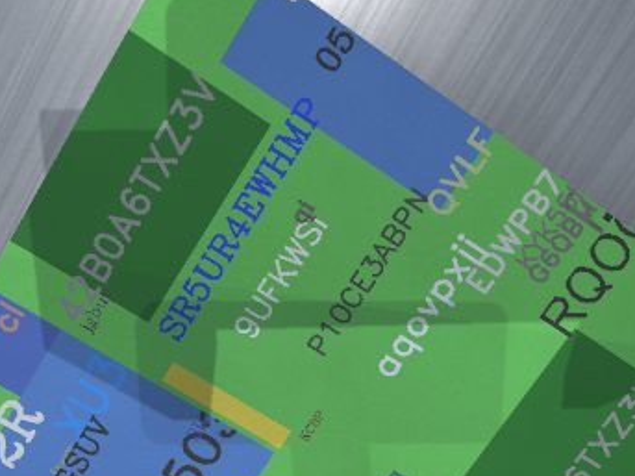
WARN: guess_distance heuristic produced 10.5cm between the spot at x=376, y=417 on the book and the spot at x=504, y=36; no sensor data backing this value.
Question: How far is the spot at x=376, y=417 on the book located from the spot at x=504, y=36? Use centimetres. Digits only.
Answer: 7.7

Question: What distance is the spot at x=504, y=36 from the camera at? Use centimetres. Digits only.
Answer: 14.9

